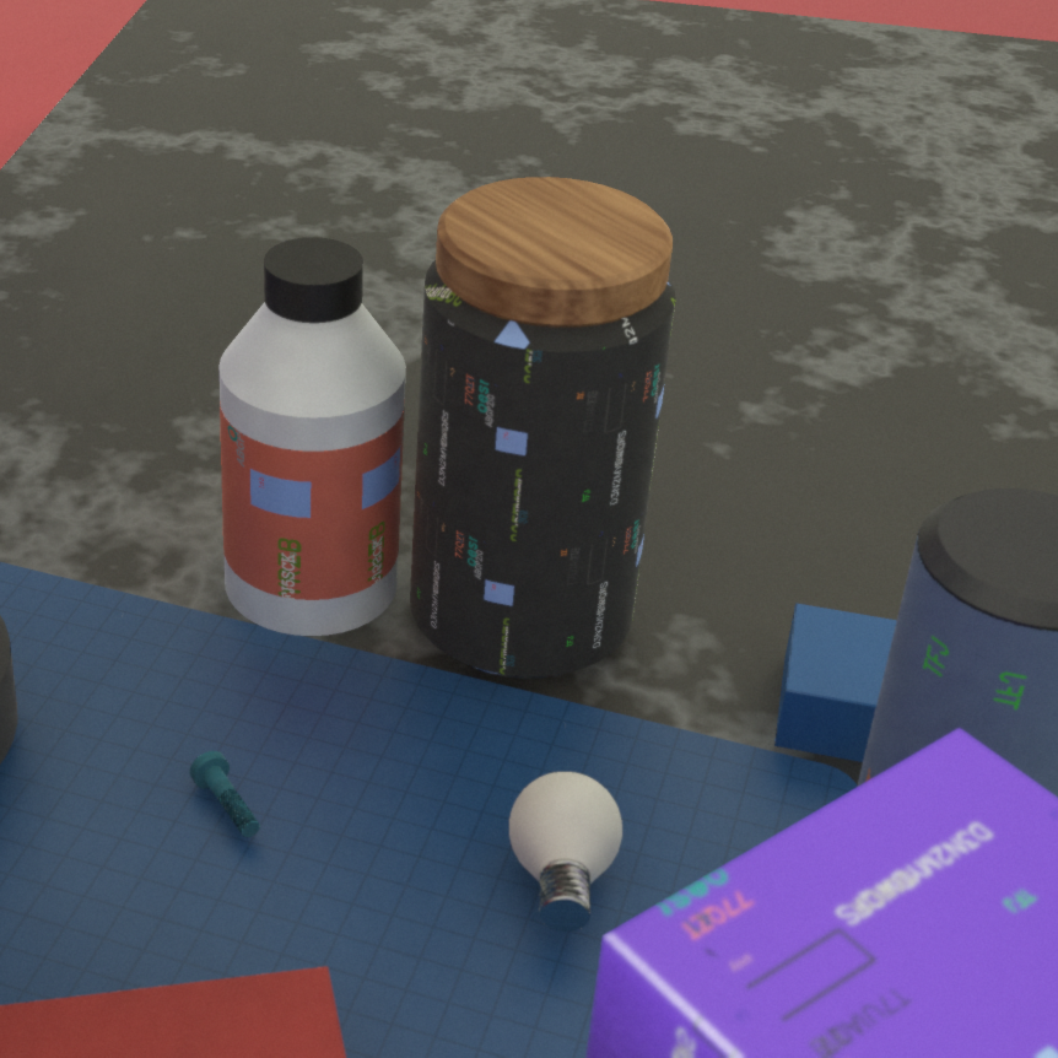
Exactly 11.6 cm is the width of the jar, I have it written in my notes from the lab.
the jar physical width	11.6 cm
